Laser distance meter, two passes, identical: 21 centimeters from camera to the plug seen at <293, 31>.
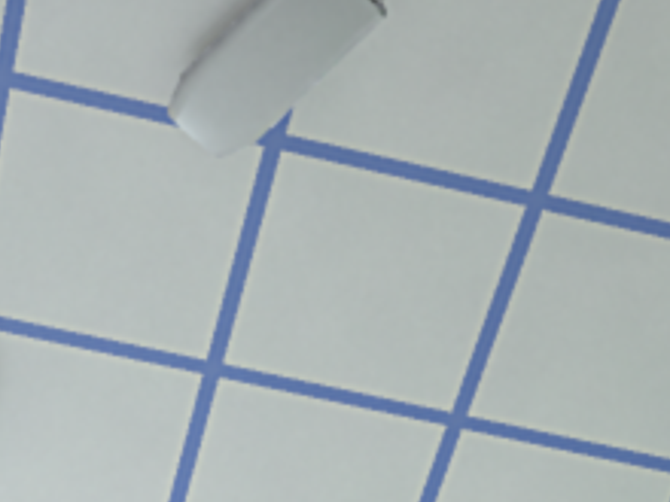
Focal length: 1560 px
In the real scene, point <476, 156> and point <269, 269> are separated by 3.5 centimeters, point to point.
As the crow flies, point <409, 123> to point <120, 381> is 6.1 centimeters.
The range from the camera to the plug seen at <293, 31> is 21 centimeters.
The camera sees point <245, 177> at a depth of 22.6 centimeters.
